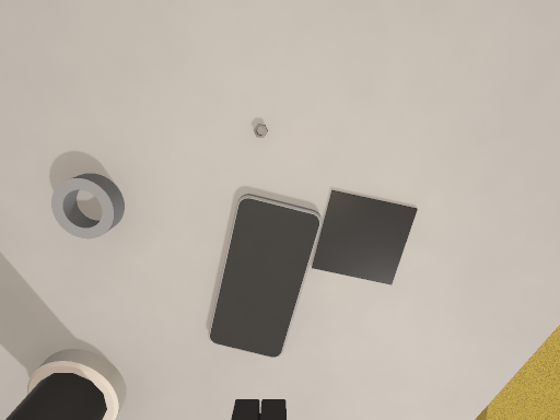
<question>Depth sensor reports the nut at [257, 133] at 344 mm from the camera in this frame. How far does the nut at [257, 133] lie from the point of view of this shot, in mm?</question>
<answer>344 mm</answer>
